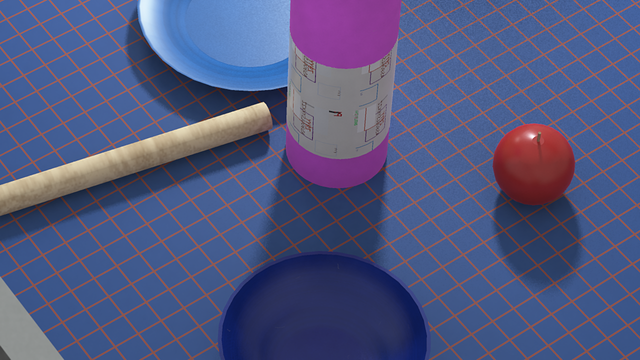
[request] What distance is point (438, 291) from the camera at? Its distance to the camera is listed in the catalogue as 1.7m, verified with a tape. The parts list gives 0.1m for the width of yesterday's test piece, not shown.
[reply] 1.7m
